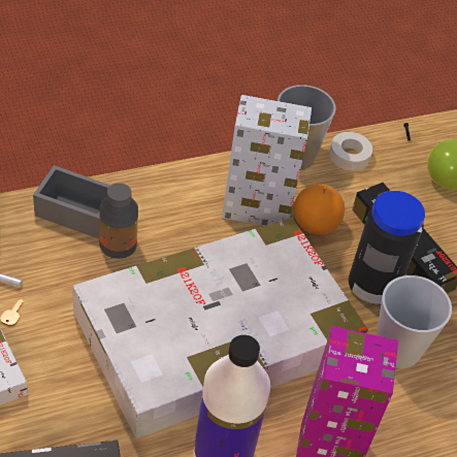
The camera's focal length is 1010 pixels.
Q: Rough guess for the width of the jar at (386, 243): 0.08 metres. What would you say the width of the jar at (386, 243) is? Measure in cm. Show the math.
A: Depth ≈ 124.3 cm
Edges: (360, 238), (412, 255)
Apparent span = √((412 − 360)² + (255 − 238)²) = 55 px
Real span = depth × apparent span ÷ focal length = 124.3 × 55 ÷ 1010 = 6.8 cm
